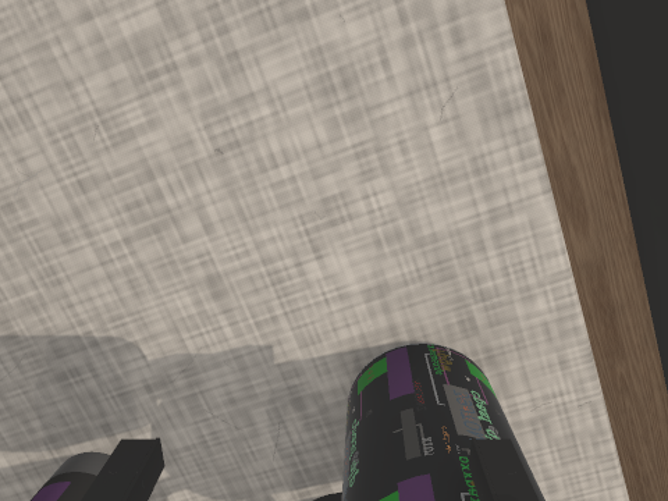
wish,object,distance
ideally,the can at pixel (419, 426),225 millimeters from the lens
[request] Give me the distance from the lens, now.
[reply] 165 millimeters
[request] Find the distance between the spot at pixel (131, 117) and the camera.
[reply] 207 millimeters
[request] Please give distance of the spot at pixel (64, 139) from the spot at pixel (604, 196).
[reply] 913 millimeters
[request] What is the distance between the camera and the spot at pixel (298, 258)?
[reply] 220 millimeters
